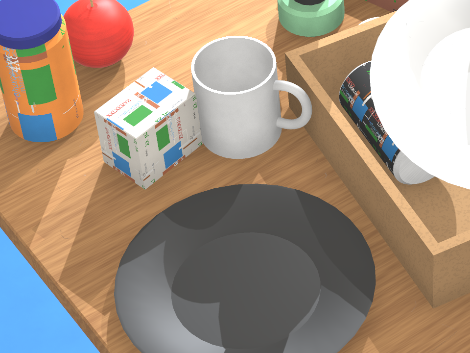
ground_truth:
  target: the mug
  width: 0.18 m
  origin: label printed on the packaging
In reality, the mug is 0.18 m wide.
